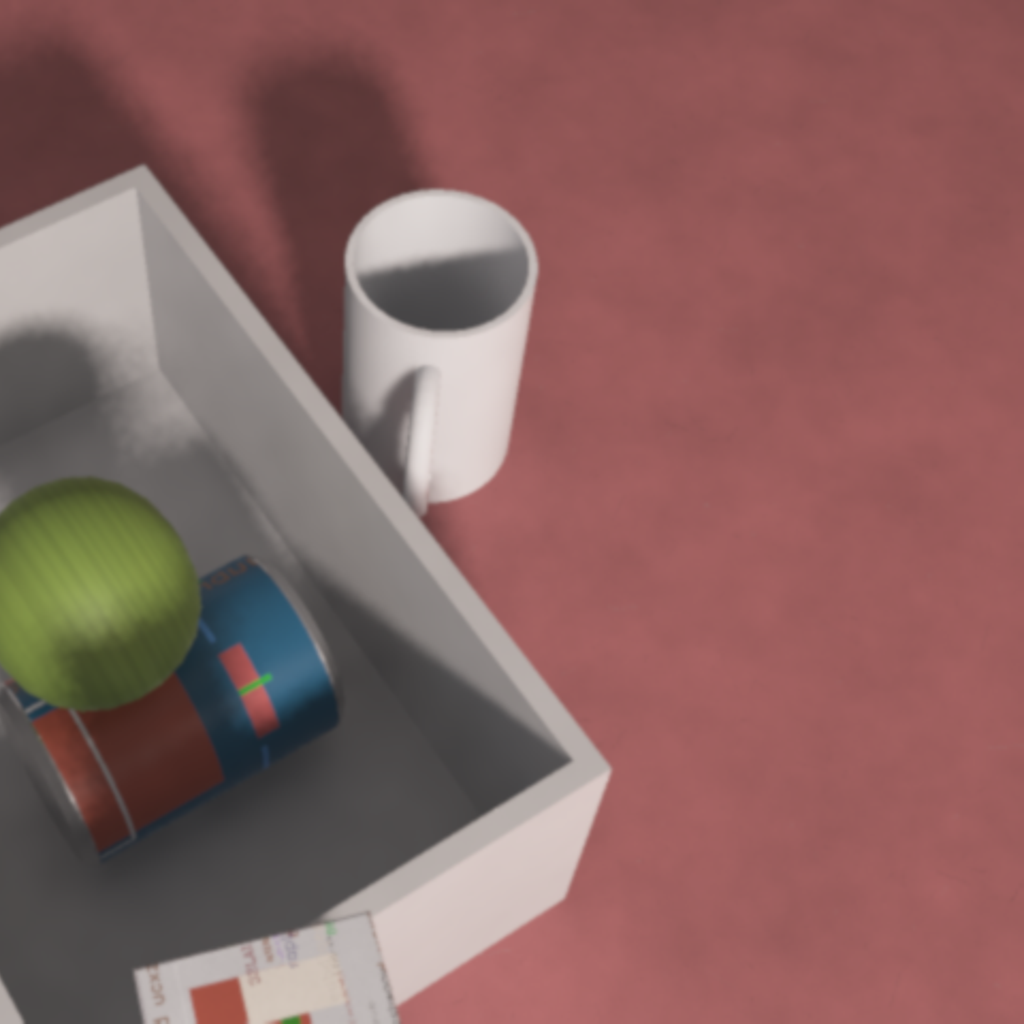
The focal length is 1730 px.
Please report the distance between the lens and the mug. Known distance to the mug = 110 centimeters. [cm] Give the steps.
Depth ≈ 110.0 cm (from the question)
So the depth is 110.0 cm.
